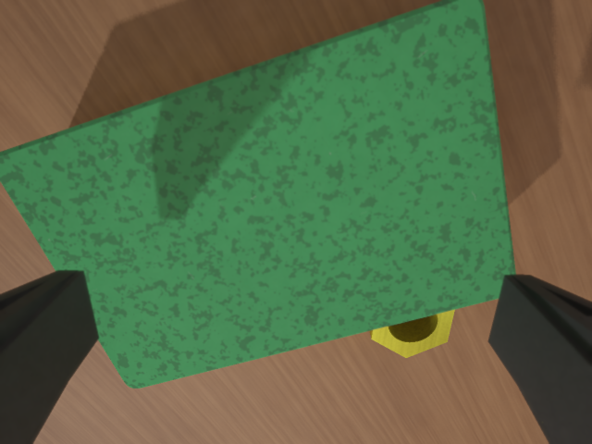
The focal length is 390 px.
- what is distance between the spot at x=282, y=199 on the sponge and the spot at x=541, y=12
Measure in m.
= 0.088
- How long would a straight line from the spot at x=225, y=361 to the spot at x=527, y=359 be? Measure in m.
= 0.076
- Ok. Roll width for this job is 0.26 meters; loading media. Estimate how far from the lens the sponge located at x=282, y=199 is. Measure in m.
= 0.094
